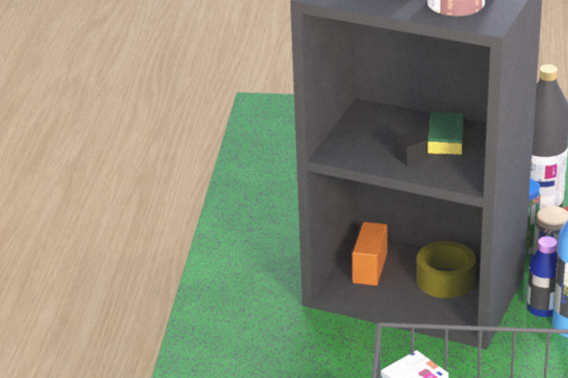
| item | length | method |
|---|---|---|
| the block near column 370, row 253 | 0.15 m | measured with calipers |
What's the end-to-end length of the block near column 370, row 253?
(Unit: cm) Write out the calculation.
True size ≈ 15.0 cm (as stated)
So the length is 15.0 cm.
